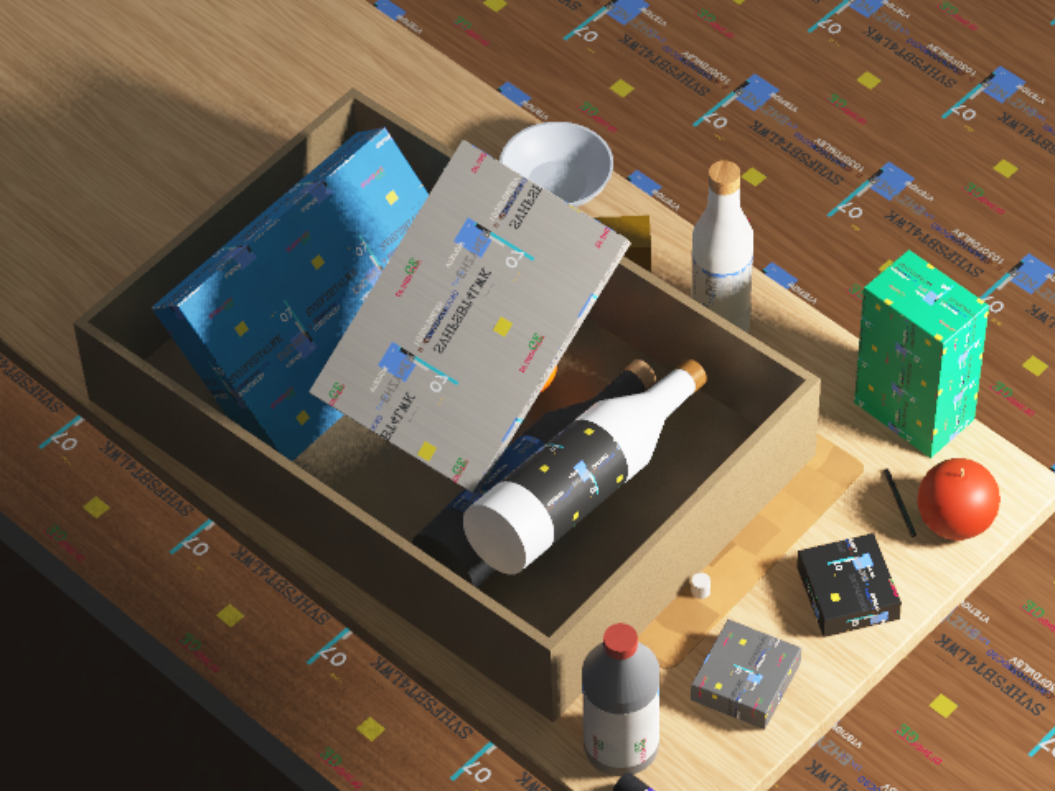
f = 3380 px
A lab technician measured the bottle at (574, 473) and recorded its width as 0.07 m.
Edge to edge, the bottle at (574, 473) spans 0.07 m.
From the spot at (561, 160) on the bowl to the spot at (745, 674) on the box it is 0.66 m.
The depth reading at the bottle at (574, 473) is 3.03 m.
